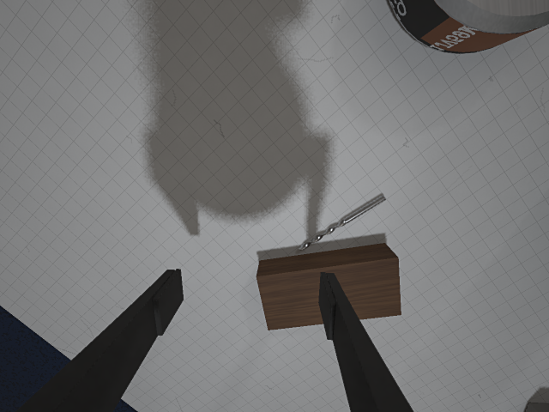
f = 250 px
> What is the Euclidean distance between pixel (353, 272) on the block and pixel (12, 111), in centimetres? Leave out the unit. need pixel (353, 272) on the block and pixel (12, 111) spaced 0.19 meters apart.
21.9
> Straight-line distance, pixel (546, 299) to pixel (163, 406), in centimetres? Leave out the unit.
29.2
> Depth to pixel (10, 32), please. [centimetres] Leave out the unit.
13.4
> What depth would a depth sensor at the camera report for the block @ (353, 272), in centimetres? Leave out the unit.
14.2
